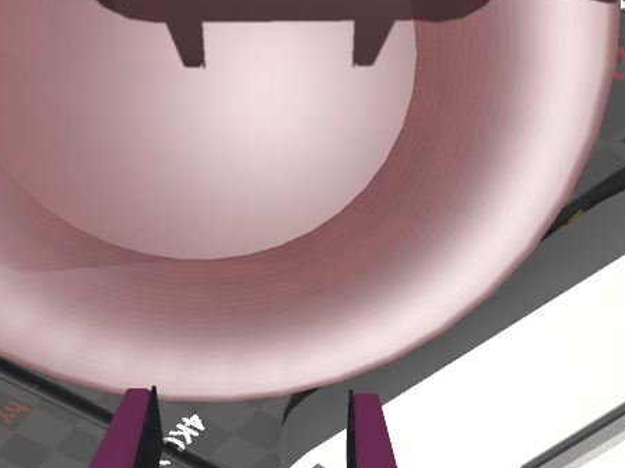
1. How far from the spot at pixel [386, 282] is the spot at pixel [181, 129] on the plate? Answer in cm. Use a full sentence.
From the spot at pixel [181, 129] on the plate to the spot at pixel [386, 282] it is 7.1 centimetres.
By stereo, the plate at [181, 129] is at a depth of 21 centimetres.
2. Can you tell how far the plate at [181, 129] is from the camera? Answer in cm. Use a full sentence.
The z-distance from the camera to the plate at [181, 129] is 21 centimetres.
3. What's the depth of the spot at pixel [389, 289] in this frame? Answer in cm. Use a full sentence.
The camera sees the spot at pixel [389, 289] at a depth of 22.9 centimetres.
